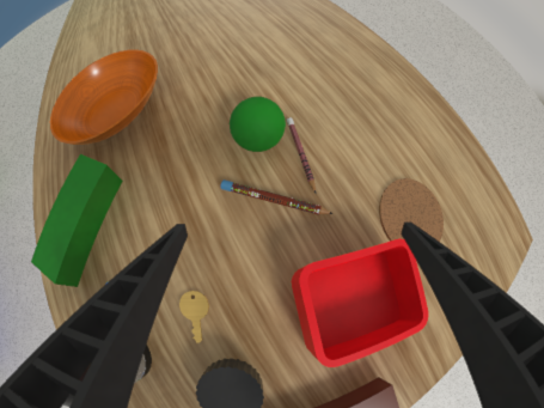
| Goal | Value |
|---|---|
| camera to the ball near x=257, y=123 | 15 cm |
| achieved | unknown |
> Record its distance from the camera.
About 21 cm.
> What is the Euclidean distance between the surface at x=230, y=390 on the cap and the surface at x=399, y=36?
Estimated: 234 cm.
